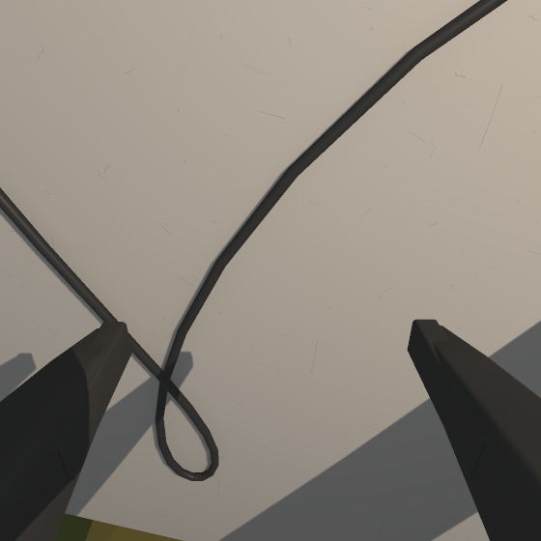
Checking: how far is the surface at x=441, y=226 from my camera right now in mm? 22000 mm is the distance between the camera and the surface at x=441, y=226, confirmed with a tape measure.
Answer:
It looks closer to 200 mm, so I'd double-check that 22000 mm.
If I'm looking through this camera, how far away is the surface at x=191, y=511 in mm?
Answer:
336 mm
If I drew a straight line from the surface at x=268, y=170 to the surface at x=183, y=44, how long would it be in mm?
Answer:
61 mm
